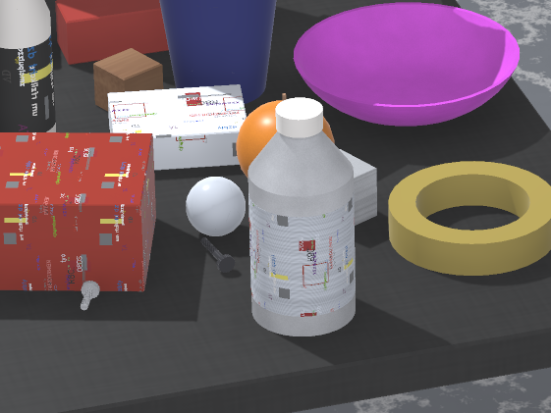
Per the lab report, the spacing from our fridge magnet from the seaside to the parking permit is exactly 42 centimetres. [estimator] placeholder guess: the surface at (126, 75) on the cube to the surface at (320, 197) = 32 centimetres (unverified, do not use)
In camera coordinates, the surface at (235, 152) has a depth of 322 centimetres.
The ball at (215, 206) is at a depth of 311 centimetres.
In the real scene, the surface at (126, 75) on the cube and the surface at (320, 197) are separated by 33 centimetres, point to point.
